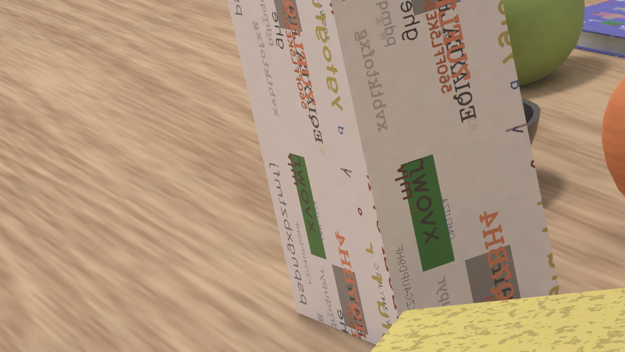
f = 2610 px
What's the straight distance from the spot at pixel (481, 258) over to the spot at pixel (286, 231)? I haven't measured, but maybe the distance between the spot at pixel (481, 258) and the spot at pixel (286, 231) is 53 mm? 93 mm.
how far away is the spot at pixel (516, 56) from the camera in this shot 1268 mm.
